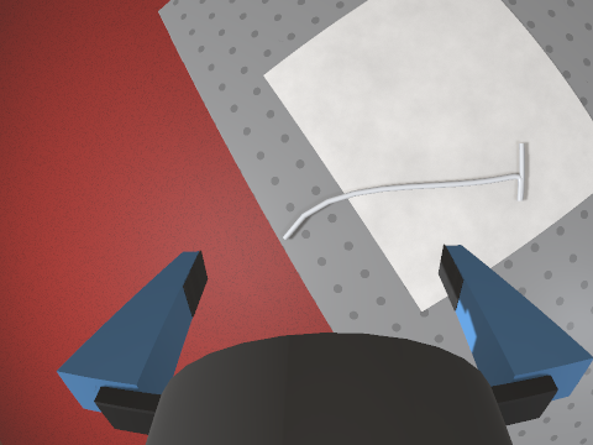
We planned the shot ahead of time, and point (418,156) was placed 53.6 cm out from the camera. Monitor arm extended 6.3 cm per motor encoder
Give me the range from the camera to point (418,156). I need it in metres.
0.536 metres
